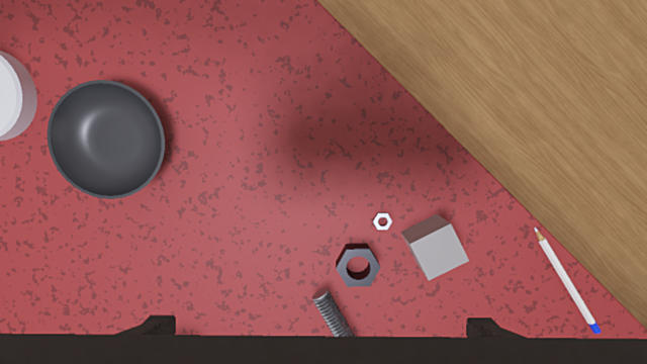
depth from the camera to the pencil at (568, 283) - 0.36 metres
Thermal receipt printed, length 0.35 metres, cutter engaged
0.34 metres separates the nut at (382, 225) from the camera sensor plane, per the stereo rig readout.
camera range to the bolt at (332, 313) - 0.33 metres
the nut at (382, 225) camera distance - 0.34 metres
